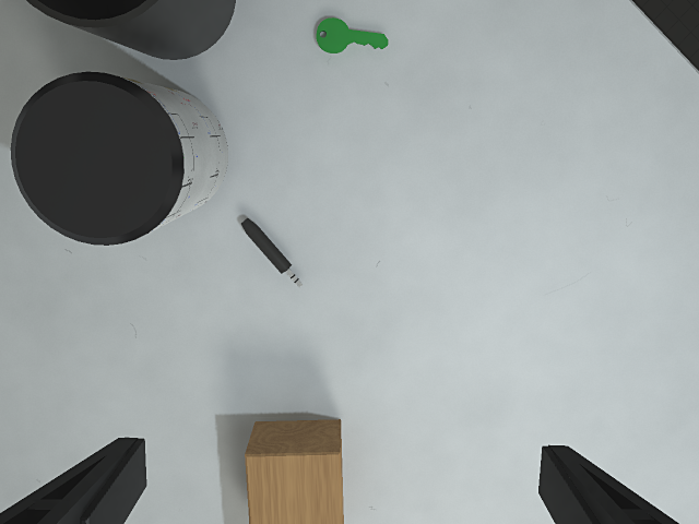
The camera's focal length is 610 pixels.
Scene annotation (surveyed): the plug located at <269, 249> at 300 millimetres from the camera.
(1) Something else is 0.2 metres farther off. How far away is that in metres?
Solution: 0.5
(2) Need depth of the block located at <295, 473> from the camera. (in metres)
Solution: 0.294
